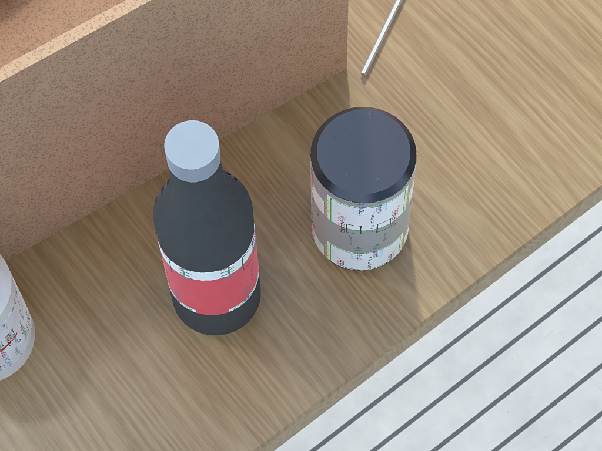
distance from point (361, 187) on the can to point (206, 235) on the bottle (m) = 0.108
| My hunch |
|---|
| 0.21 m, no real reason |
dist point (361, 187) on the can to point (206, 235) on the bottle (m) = 0.108
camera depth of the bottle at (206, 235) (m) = 0.992
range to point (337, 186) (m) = 1.041
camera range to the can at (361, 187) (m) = 1.04
